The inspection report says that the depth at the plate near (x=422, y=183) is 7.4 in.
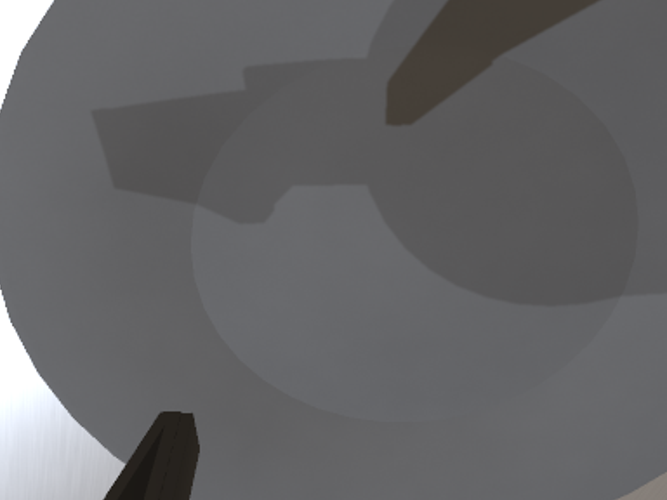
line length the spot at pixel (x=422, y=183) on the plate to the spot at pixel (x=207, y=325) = 3.1 in.
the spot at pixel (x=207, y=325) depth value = 8.4 in.
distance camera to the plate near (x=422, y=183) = 7.4 in.
